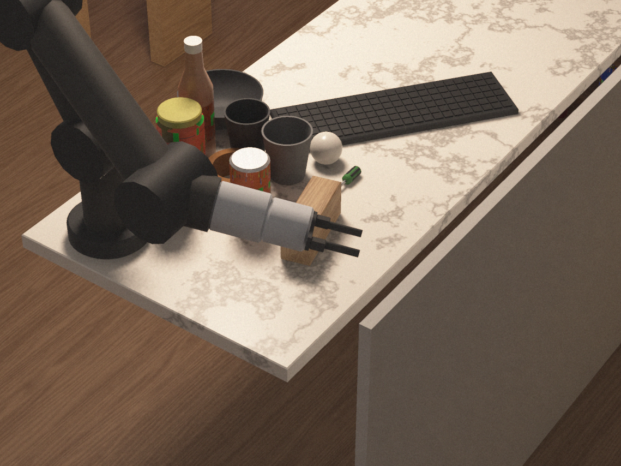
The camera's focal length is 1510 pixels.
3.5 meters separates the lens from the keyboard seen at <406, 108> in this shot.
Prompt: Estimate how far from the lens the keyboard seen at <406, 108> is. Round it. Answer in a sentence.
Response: It's 3.5 meters away.

